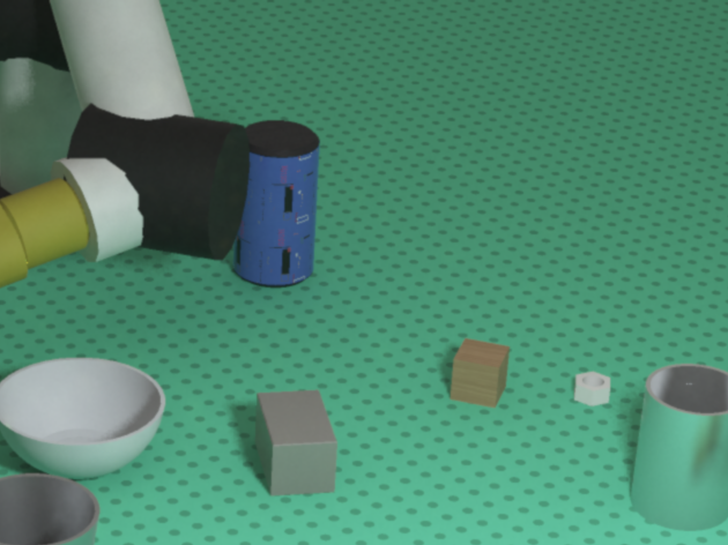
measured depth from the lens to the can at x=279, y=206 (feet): 6.2
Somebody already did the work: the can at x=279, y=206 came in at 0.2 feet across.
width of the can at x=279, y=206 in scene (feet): 0.2
